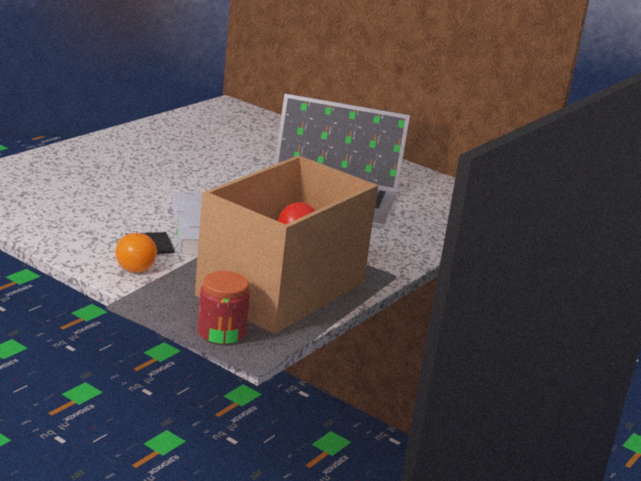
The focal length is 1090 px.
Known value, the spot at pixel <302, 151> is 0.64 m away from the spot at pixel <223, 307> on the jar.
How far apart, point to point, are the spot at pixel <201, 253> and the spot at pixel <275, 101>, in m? approximately 0.86 m
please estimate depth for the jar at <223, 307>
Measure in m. approximately 1.44 m
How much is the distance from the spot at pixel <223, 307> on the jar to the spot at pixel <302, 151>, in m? 0.64 m
